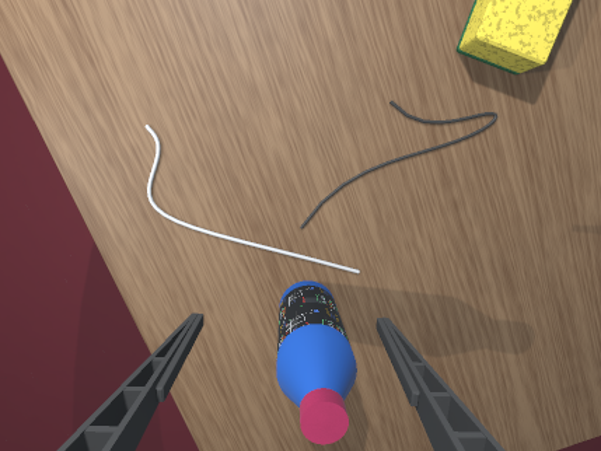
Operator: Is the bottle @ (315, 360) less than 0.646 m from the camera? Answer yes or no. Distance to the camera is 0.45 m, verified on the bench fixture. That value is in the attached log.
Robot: yes
